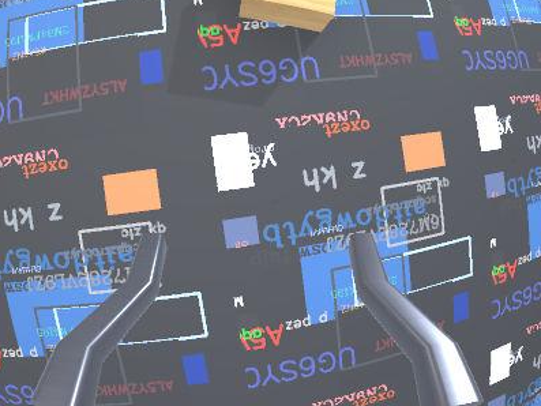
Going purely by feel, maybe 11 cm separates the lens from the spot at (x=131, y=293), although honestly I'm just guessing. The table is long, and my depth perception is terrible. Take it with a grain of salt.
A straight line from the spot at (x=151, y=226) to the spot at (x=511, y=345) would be 25 cm long.
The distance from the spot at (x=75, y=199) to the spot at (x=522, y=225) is 27 cm.
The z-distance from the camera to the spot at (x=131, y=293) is 13 cm.
